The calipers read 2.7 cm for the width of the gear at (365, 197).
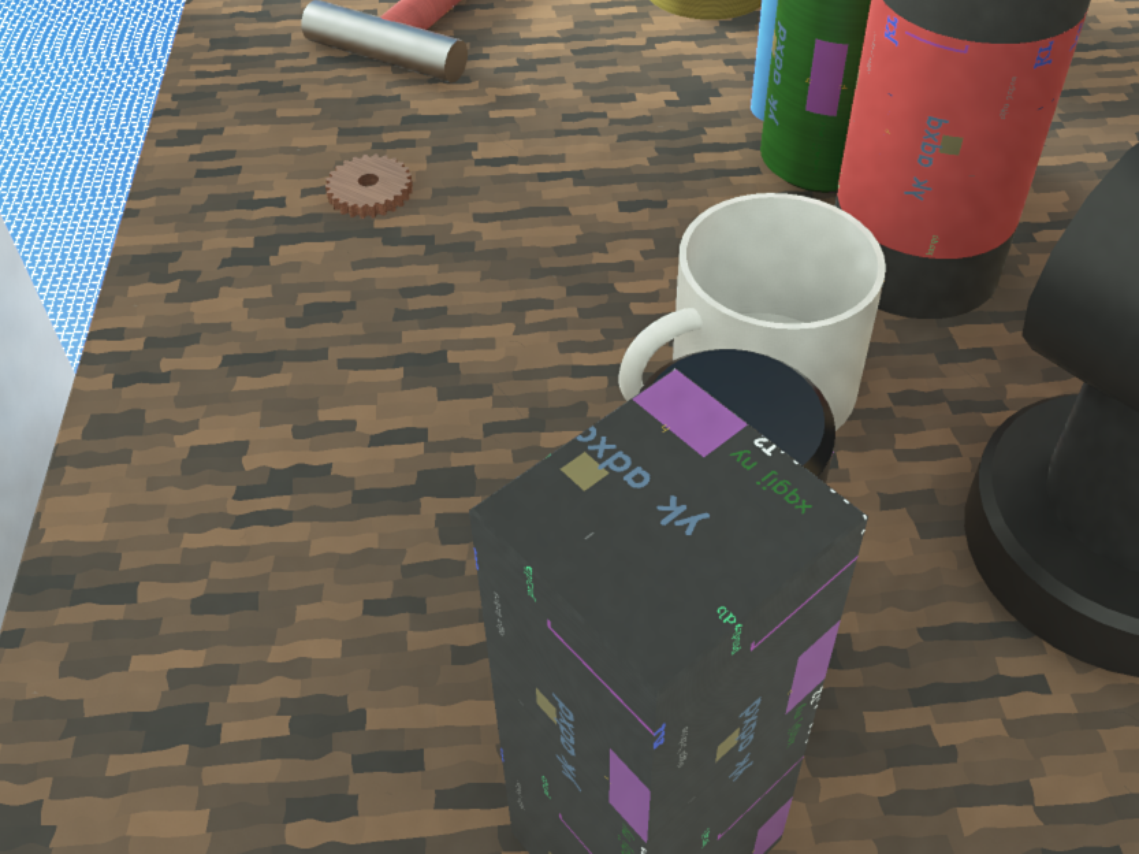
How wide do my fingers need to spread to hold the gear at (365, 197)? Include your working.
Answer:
Actual size = 2.7 cm (from the question)
No estimate is needed, so the answer is 2.7 cm.
